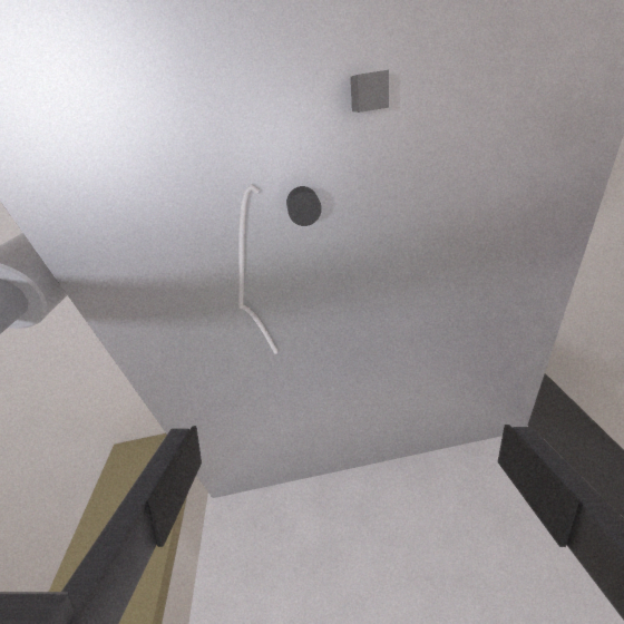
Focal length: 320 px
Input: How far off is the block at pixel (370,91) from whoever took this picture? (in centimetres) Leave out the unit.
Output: 29.2
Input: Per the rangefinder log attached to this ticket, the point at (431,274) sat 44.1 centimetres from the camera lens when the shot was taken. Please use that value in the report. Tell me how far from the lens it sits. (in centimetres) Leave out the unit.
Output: 44.1
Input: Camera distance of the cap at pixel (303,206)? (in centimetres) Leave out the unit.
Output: 34.2
